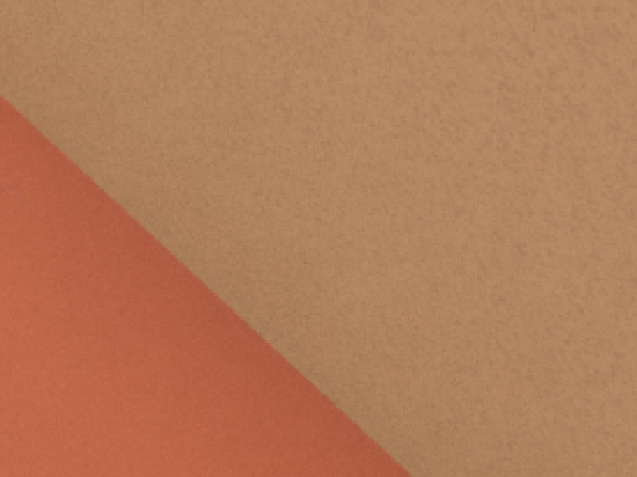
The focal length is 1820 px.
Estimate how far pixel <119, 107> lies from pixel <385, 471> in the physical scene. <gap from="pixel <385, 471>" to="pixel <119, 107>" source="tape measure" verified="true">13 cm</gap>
13 cm
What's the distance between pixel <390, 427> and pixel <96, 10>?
about 14.4 cm
